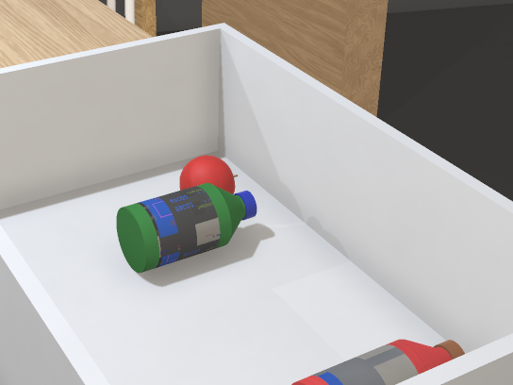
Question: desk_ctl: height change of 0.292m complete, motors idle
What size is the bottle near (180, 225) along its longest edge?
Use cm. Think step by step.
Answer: Distance ≈ 101.5 cm
Opposite edges: (120, 243), (256, 203)
Size in the image = √((256 - 120)² + (243 - 203)²) = 142 px
Focal length ≈ 970 px
Real size = distance × size in the image / focal length = 101.5 × 142 / 970 = 14.9 cm
